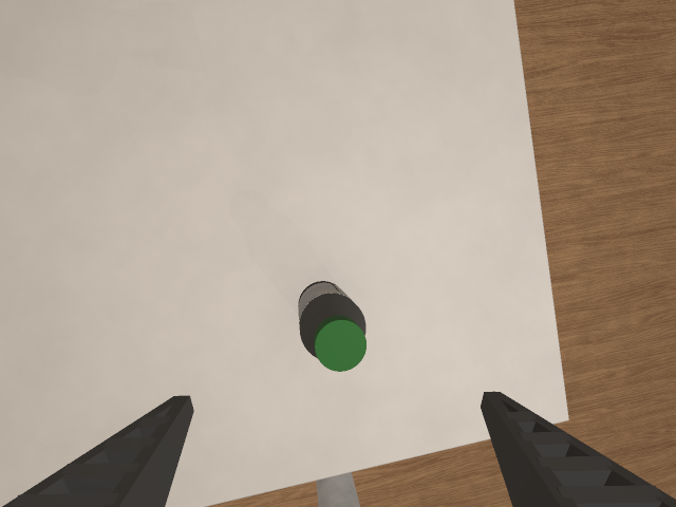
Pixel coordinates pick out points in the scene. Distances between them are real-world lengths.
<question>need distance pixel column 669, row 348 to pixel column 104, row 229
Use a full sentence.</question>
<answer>The 3D distance between pixel column 669, row 348 and pixel column 104, row 229 comes to 186.4 cm.</answer>
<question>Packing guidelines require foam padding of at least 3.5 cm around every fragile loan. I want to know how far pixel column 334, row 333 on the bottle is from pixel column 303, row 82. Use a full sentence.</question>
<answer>Between pixel column 334, row 333 on the bottle and pixel column 303, row 82, the distance is 24 cm.</answer>
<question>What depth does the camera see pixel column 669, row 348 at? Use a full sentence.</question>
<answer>Relative to the camera, pixel column 669, row 348 sits at a depth of 139.6 cm.</answer>
